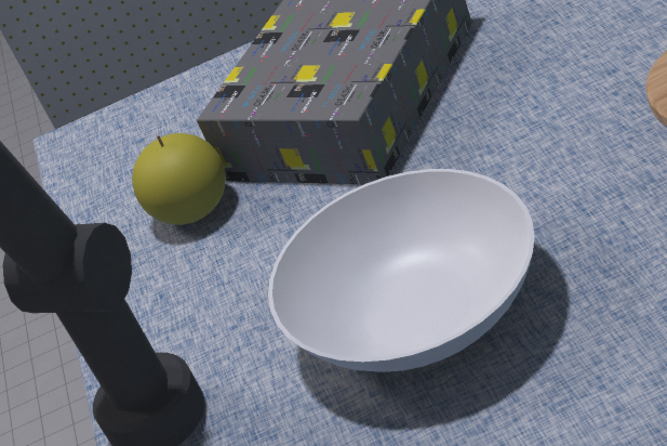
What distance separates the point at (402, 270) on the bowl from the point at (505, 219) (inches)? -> About 3.4 in apart.
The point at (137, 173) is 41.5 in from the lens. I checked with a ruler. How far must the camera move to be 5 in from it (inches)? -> That comes to 36.5 in.
